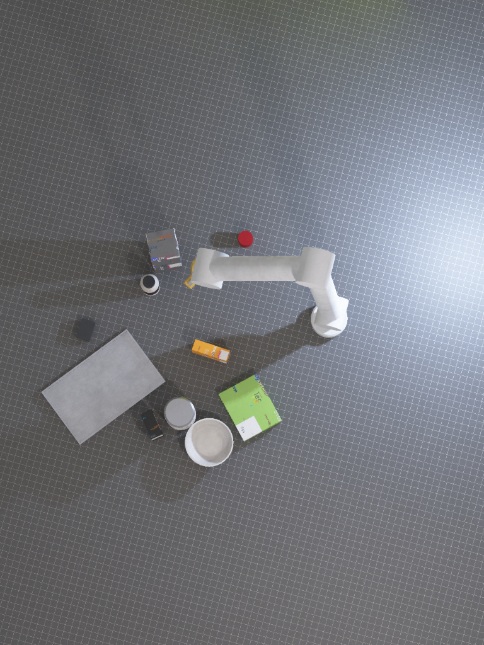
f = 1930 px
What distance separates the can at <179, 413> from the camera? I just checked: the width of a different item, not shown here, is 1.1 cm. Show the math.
Physical span ≈ 7.8 cm
Opposite edges: (168, 401), (191, 424)
Span in pixels = √((191 − 168)² + (424 − 401)²) = 33 px
Depth = focal length × physical span ÷ span in pixels = 1930 × 7.8 ÷ 33 = 456.2 cm
